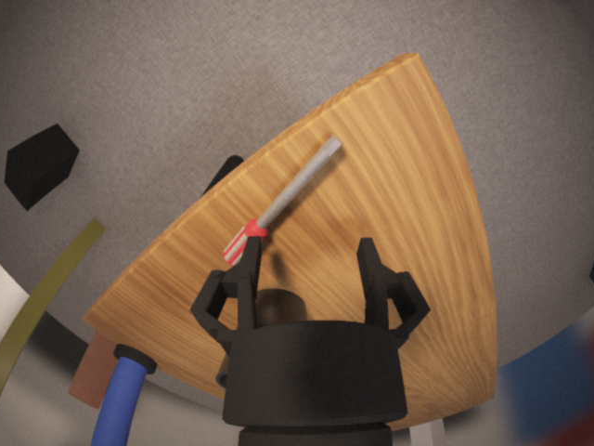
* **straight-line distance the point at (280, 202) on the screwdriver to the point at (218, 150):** 100.8 cm
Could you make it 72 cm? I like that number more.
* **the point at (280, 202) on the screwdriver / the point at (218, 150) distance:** 100.8 cm
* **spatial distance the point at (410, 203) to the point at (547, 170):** 162 cm
